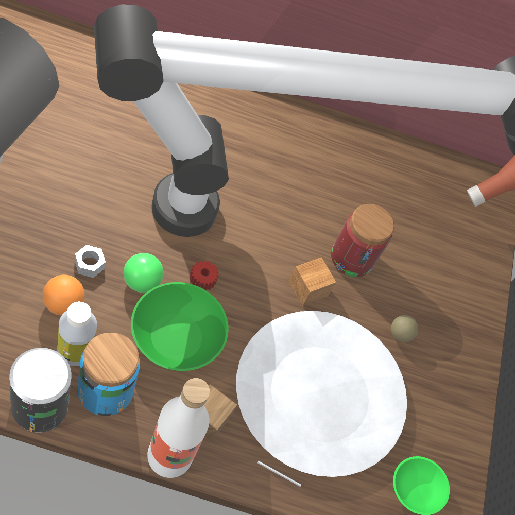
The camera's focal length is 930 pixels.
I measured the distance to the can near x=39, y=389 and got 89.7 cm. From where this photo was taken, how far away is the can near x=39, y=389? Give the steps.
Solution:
Distance = 89.7 cm (from the question)
So the depth is 89.7 cm.
